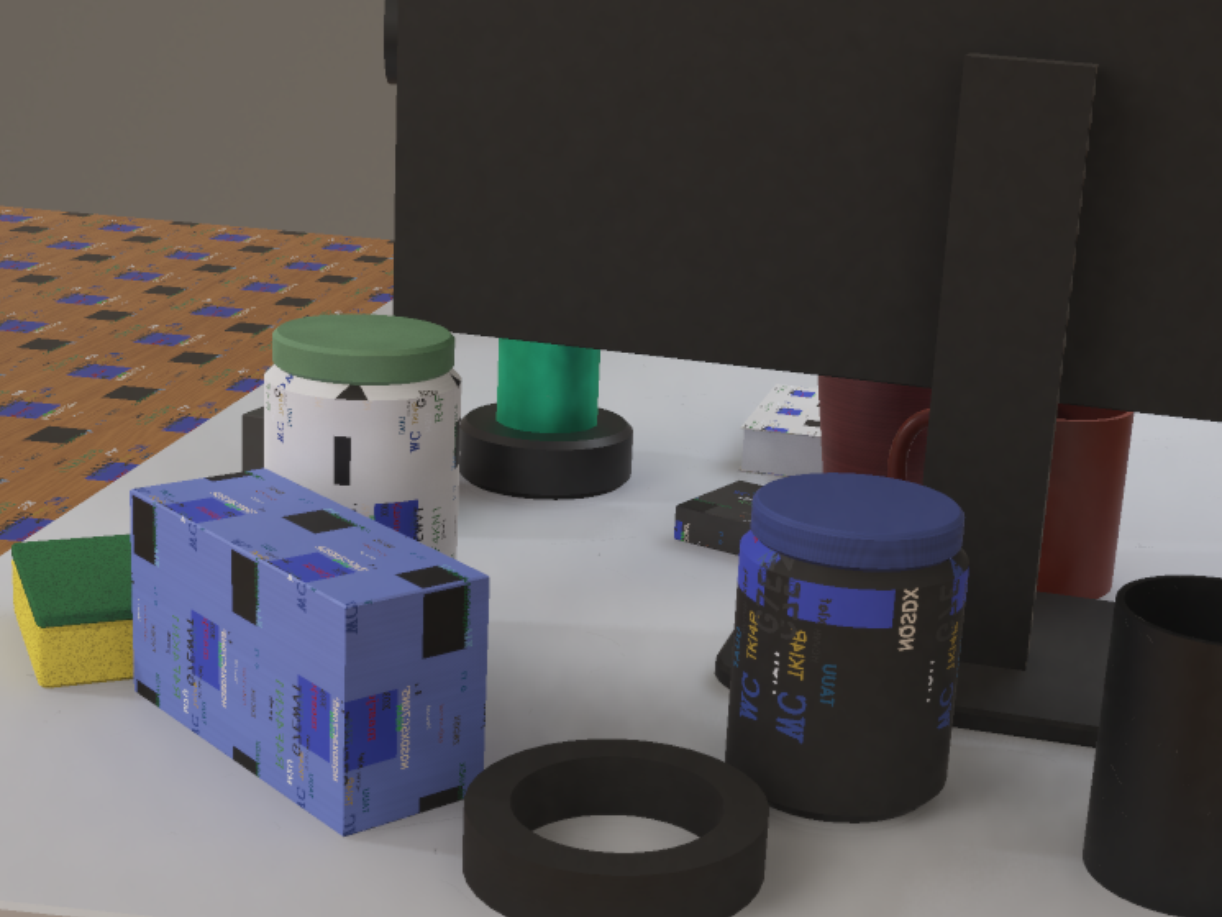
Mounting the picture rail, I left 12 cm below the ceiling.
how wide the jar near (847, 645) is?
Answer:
It measures about 8.6 cm.
